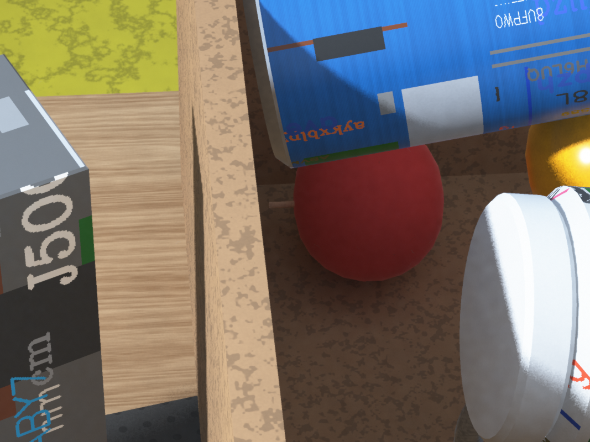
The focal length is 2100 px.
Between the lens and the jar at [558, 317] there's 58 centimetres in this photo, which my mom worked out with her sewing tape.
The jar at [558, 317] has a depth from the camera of 58 centimetres.
